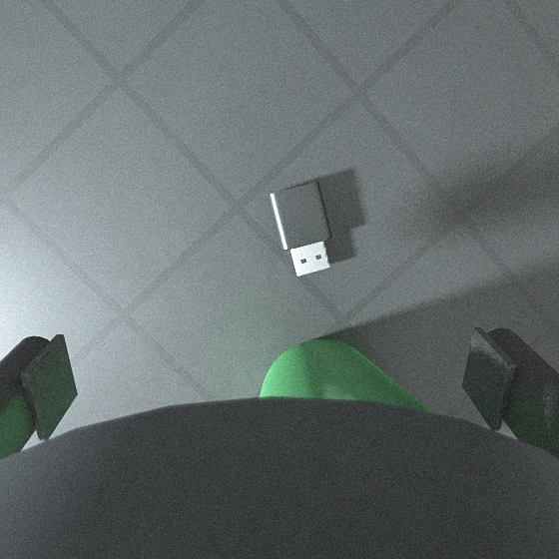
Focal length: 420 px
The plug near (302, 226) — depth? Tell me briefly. The plug near (302, 226) is at a depth of 0.147 meters.
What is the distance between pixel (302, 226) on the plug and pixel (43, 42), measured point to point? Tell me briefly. A string stretched from pixel (302, 226) on the plug to pixel (43, 42) would measure 0.108 meters.
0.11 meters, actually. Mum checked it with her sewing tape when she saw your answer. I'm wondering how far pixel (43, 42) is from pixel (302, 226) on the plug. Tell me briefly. From pixel (302, 226) on the plug to pixel (43, 42) it is 0.11 meters.
